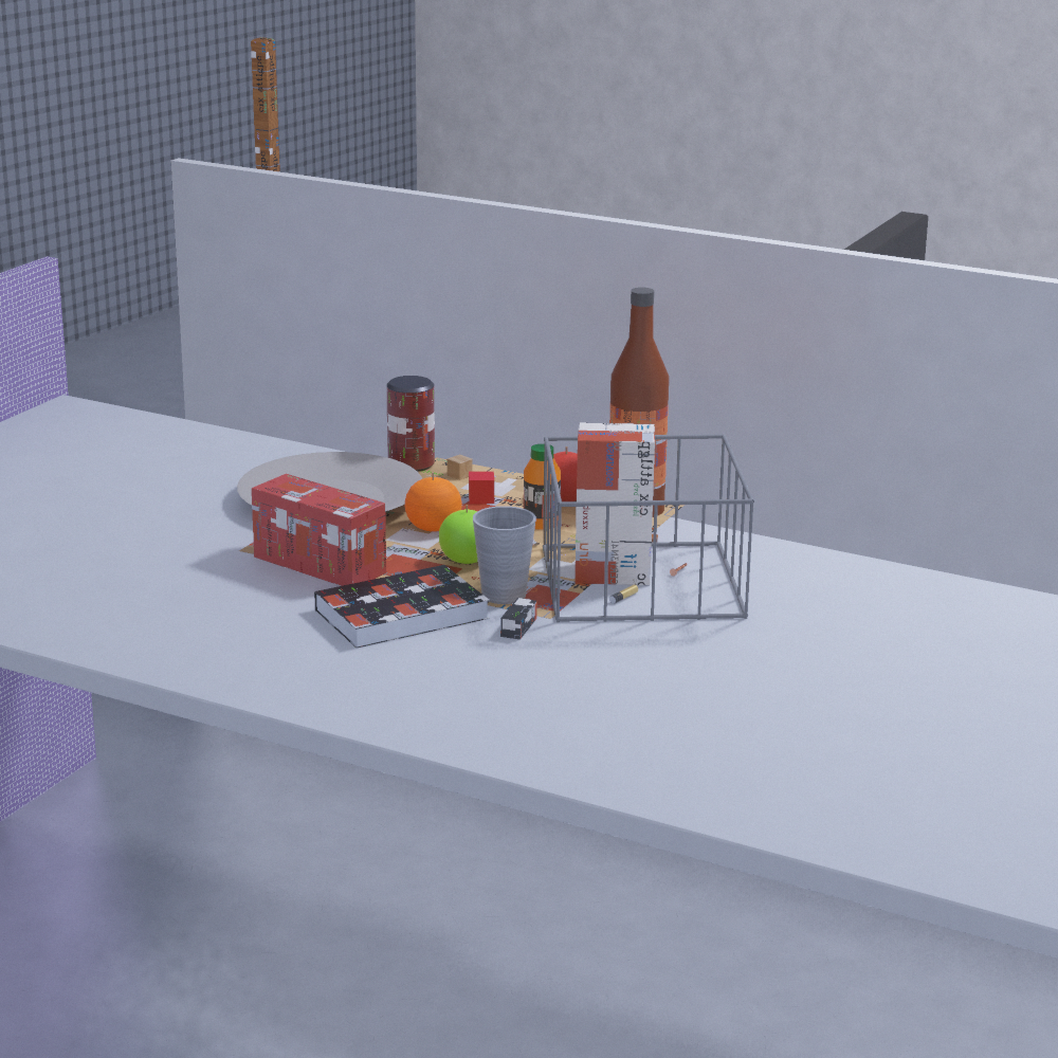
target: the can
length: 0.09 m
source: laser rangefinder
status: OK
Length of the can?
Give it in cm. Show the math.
Real size ≈ 9.0 cm (your figure)
No estimate is needed, so the answer is 9.0 cm.
